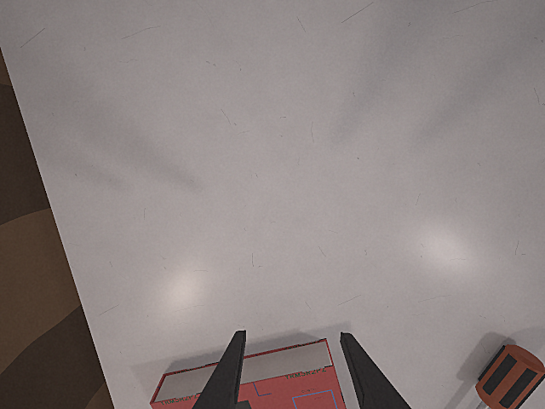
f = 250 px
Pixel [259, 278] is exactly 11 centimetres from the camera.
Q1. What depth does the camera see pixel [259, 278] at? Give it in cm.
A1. 11

